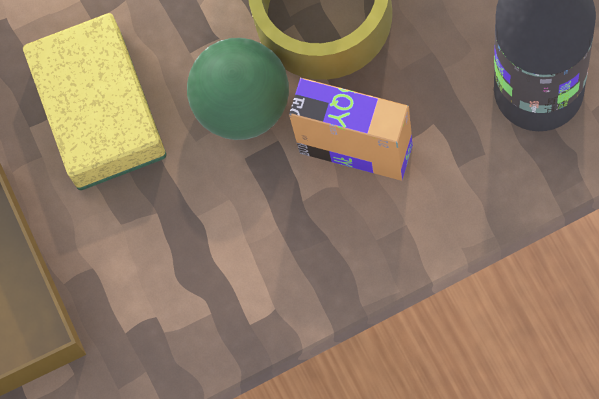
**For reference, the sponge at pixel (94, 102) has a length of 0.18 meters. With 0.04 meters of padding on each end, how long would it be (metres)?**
0.26 meters

